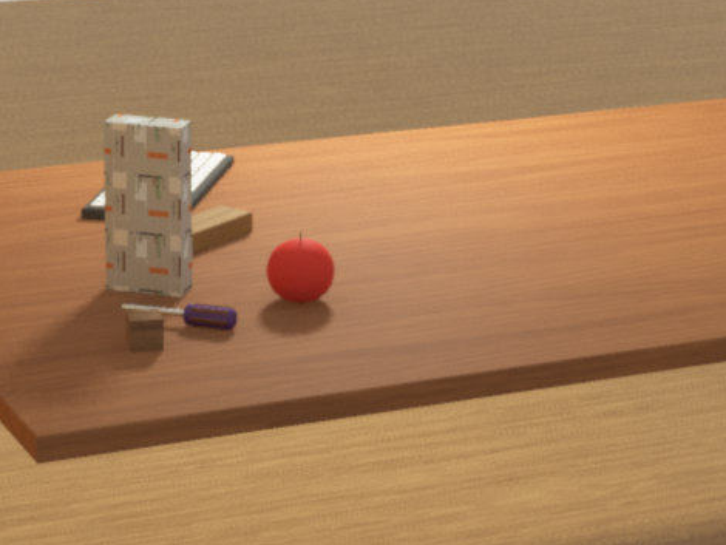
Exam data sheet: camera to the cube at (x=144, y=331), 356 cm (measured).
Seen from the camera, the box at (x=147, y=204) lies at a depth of 377 cm.
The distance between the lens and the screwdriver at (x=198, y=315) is 366 cm.
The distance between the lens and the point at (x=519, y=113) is 824 cm.
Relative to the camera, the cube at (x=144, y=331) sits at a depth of 356 cm.
